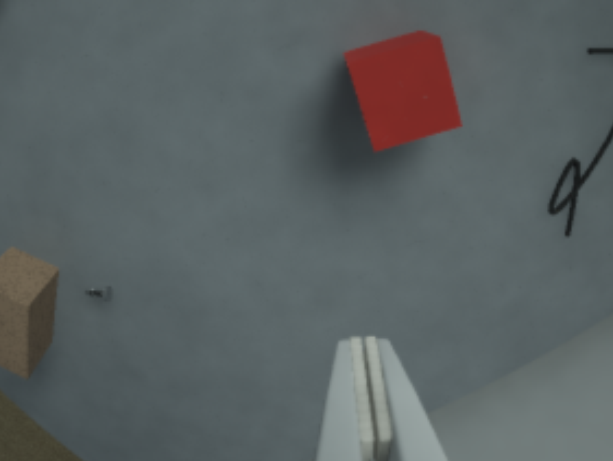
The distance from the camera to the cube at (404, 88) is 8.7 inches.
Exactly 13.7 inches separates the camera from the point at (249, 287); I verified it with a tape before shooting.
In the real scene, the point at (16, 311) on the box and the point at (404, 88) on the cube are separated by 12 inches, point to point.
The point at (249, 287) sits 13.7 inches from the camera.
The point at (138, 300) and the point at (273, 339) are 4.4 inches apart.
